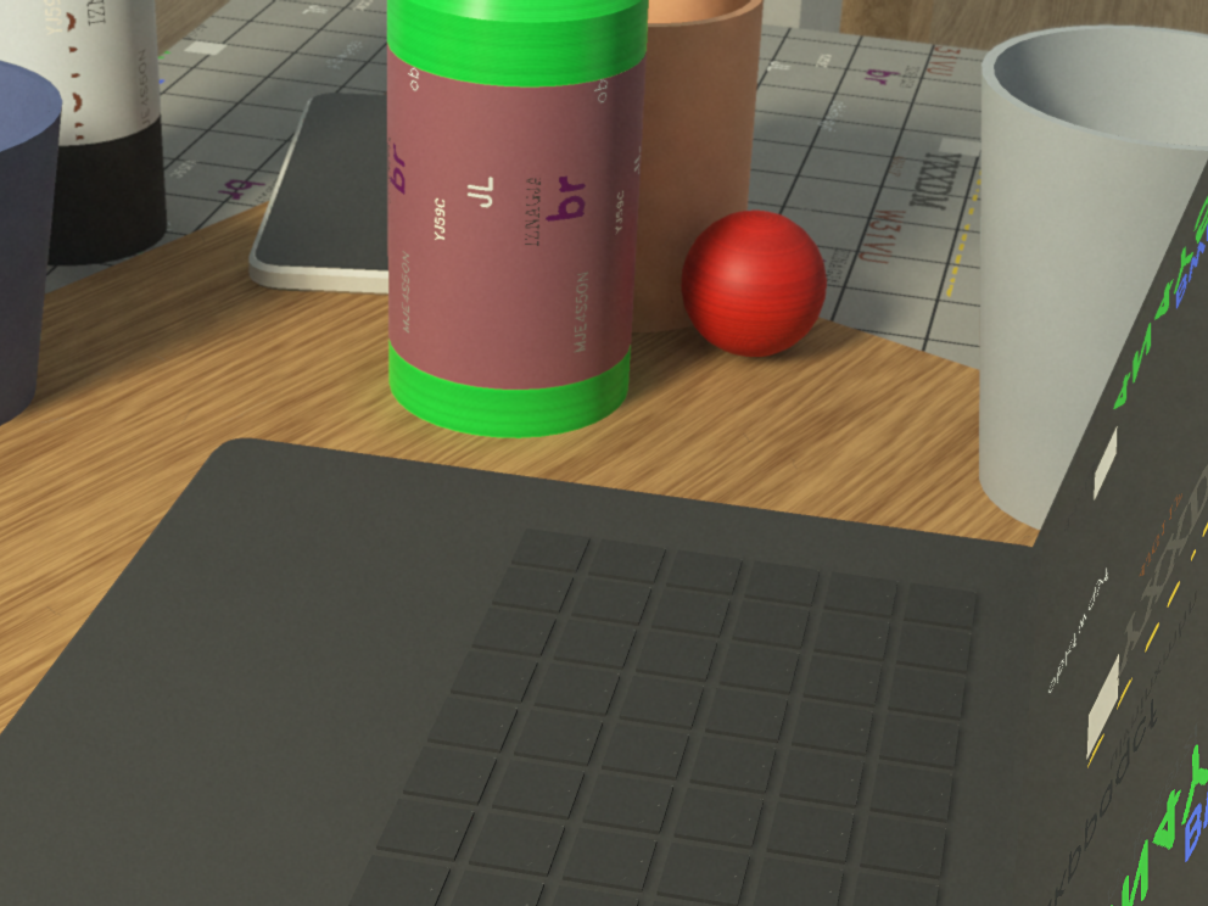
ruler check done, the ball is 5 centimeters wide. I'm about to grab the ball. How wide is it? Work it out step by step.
Physical span = 5.0 cm (given)
There's nothing to calculate: the width is 5.0 cm.
